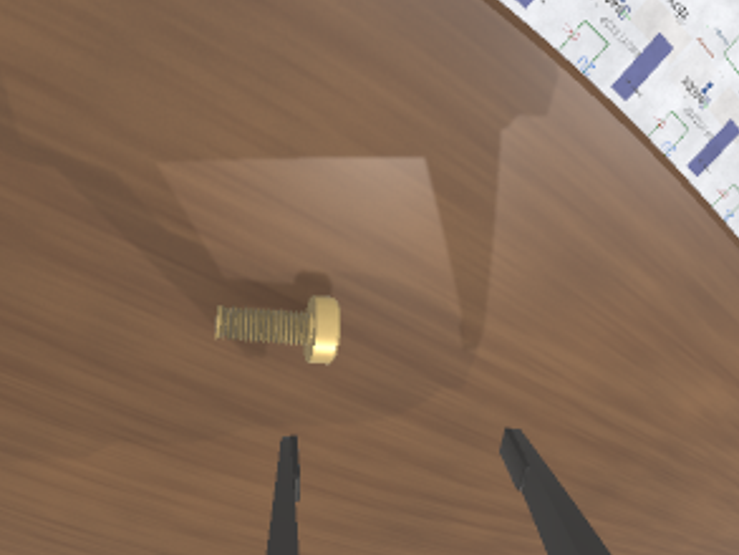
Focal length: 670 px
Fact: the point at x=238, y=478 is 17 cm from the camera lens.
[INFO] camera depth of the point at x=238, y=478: 17 cm
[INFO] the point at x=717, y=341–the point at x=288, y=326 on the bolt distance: 11.7 cm
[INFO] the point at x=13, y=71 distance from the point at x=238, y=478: 11.9 cm
